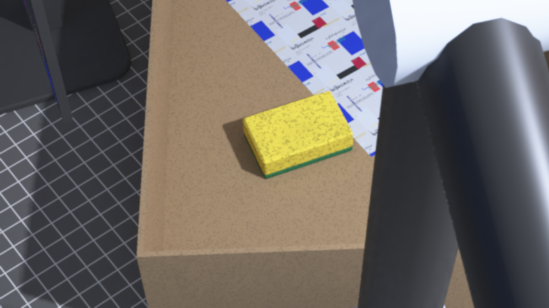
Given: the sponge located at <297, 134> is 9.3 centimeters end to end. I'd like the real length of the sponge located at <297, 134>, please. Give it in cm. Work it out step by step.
Real size = 9.3 cm (your figure)
There's nothing to calculate: the length is 9.3 cm.
